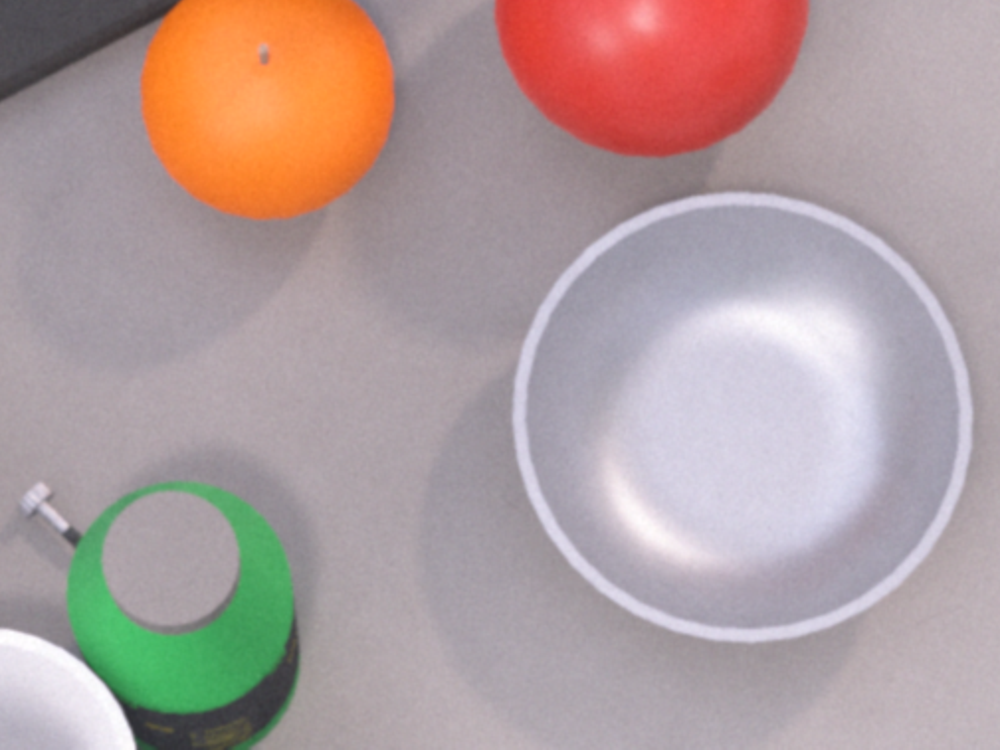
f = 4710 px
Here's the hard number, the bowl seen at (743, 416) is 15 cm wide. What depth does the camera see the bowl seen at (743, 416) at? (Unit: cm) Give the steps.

Real span = 15.0 cm (from the question)
Edges: (513, 416), (971, 416)
Span in the image = 971 - 513 = 458 px
Depth = focal length × real span / span in the image = 4710 × 15.0 / 458 = 154.3 cm
